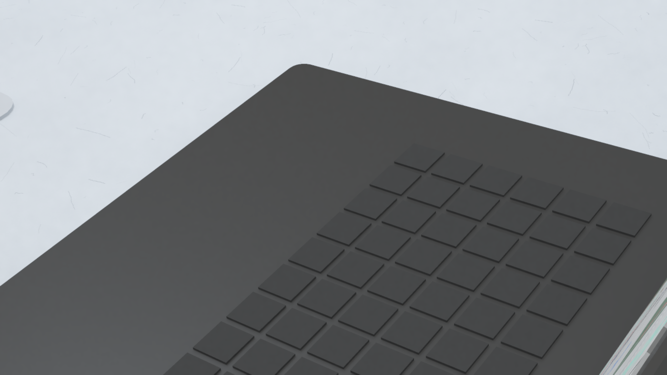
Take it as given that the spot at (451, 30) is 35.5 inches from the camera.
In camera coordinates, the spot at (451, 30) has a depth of 35.5 inches.
